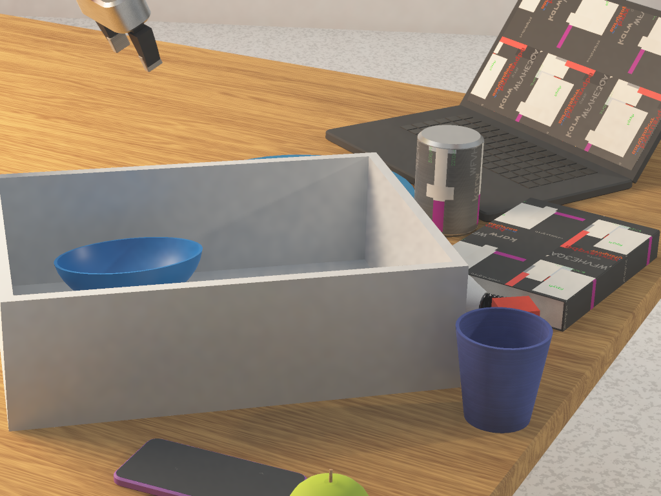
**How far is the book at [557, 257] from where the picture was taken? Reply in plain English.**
The depth is 1.6m.

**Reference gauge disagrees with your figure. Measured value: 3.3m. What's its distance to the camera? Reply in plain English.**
No need to estimate: it's 3.3m.

